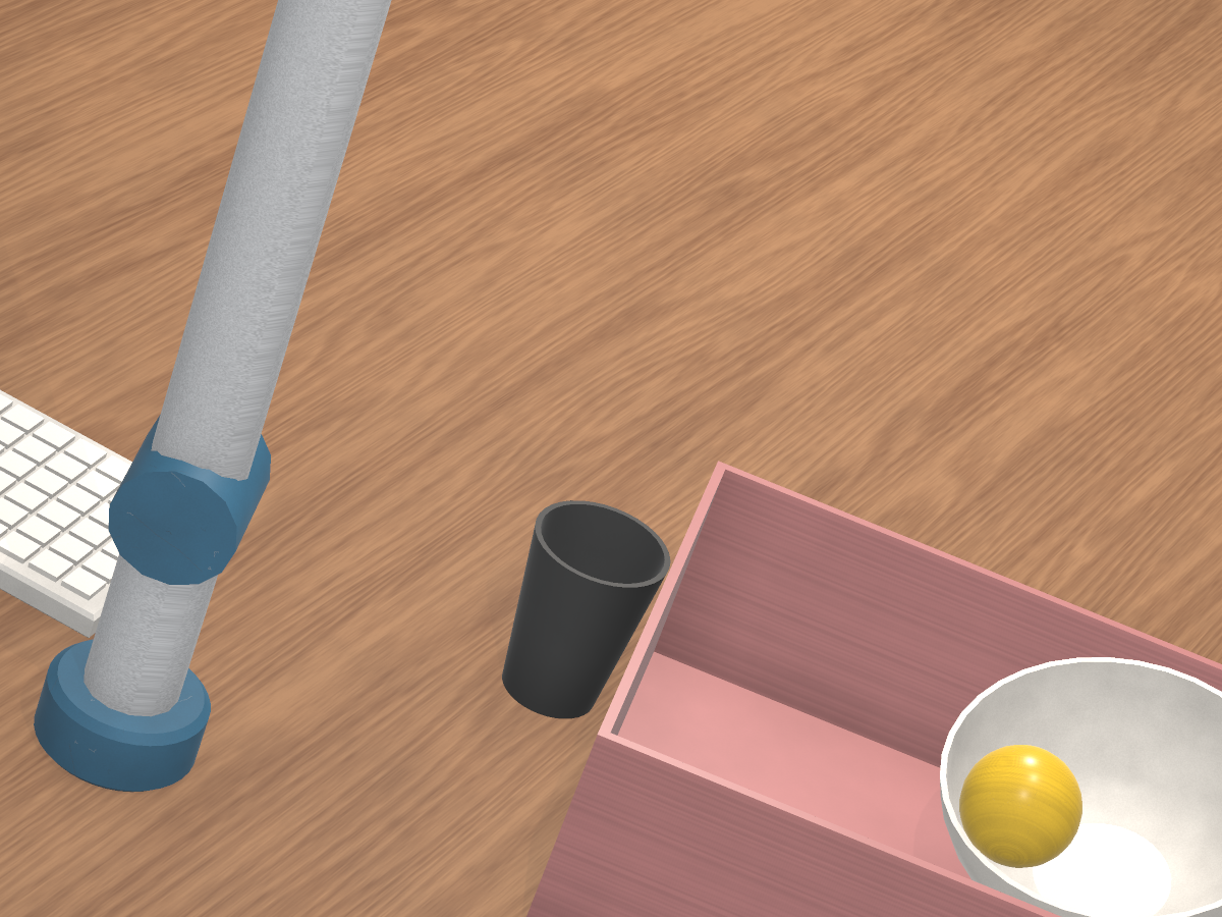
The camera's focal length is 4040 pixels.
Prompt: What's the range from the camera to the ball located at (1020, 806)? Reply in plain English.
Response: It's roughly 1.84 m from the lens.

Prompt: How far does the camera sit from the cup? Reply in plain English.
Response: About 1.96 m.

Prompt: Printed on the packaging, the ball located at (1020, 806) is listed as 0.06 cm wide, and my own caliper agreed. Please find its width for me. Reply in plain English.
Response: It looks closer to 0.06 m, so I'd double-check that 0.06 cm.

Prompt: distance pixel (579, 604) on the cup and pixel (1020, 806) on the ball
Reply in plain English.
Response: It comes to 0.25 m.

